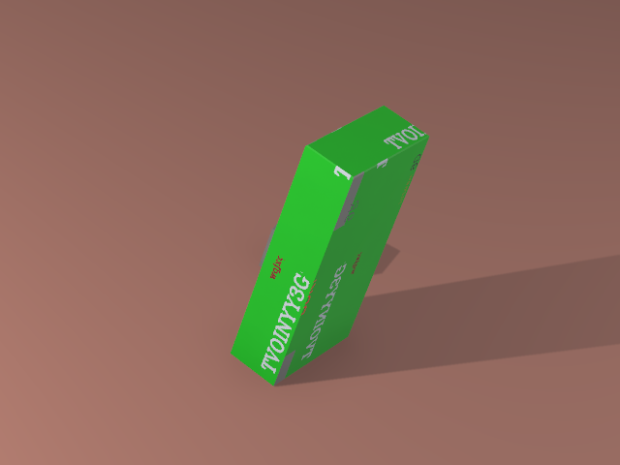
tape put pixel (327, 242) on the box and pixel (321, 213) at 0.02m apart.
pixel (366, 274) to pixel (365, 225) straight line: 0.07m
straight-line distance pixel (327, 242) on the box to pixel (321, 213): 0.02m
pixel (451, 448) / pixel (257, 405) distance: 0.14m
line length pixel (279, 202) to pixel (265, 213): 0.02m
